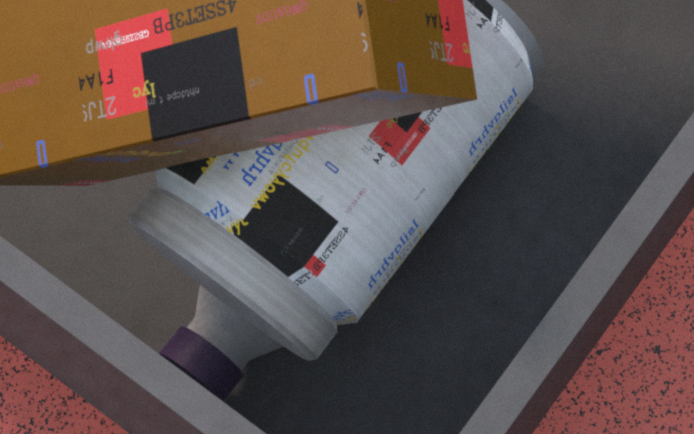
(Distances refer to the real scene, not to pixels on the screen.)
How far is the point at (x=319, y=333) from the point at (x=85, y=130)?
Straight-line distance, the point at (x=319, y=333) to the point at (x=85, y=130): 105 mm.

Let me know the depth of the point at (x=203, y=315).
Along the camera's viewing axis, the point at (x=203, y=315) is 597 mm out.

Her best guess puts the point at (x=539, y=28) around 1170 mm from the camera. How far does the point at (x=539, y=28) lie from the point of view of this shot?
The range from the camera to the point at (x=539, y=28) is 683 mm.

